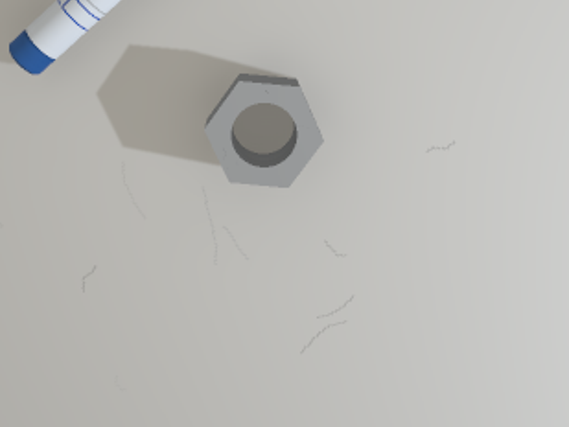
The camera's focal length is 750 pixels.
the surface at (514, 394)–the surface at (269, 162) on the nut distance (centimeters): 12.4
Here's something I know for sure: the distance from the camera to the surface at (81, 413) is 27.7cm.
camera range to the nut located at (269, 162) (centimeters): 23.7
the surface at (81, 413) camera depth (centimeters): 27.7
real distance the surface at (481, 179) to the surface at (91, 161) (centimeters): 13
